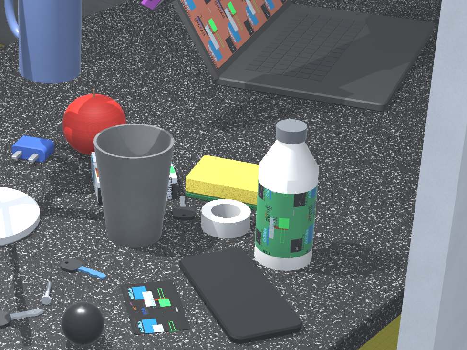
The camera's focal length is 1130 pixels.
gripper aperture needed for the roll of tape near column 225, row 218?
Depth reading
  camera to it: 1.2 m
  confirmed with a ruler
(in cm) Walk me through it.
Depth ≈ 120.0 cm (your figure)
Opposite edges: (201, 218), (250, 218)
Apparent size = 250 − 201 = 49 px
Real size = depth × apparent size / focal length = 120.0 × 49 / 1130 = 5.2 cm
